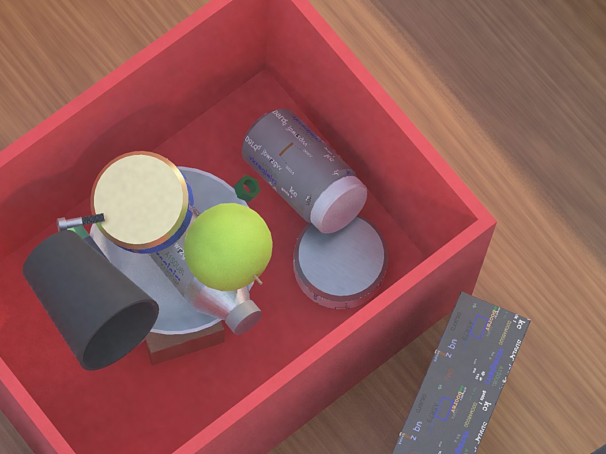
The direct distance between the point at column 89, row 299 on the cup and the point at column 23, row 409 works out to 0.1 m.
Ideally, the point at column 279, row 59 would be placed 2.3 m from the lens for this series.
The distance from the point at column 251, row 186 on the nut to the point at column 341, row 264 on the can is 0.1 m.
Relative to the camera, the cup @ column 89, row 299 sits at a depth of 1.9 m.
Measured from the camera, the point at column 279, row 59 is 2.2 m away.
